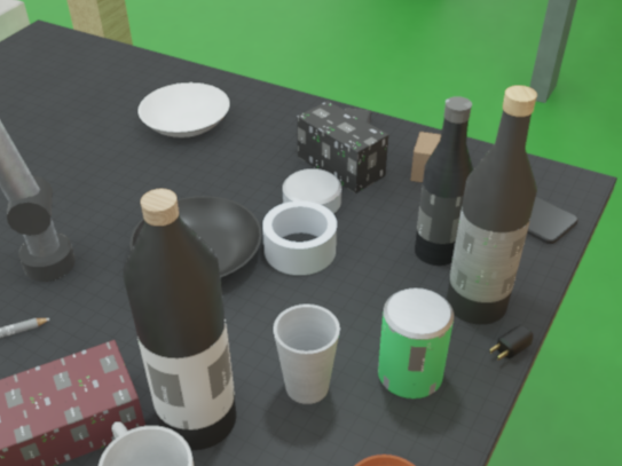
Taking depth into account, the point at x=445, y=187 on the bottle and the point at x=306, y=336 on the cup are 256 millimeters apart.
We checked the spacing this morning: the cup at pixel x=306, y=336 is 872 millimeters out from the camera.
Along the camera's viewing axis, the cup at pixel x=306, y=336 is 872 millimeters out.
